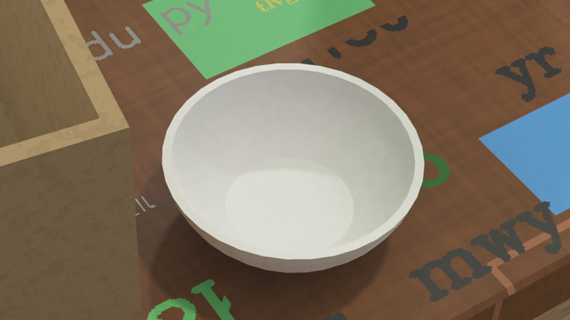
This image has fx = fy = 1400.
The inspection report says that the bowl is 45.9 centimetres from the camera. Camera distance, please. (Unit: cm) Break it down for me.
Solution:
Depth ≈ 45.9 cm (given)
There's nothing to calculate: the depth is 45.9 cm.
